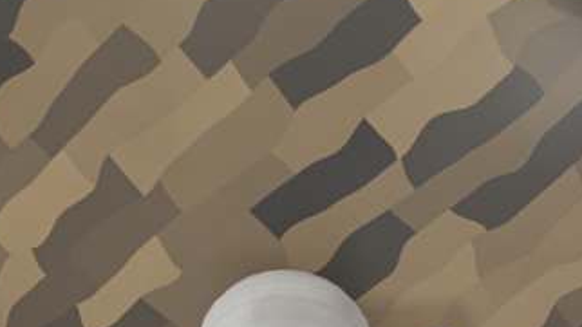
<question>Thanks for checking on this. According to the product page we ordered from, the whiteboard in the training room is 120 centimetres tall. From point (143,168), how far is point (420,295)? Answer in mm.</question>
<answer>Somewhere around 107 millimetres.</answer>
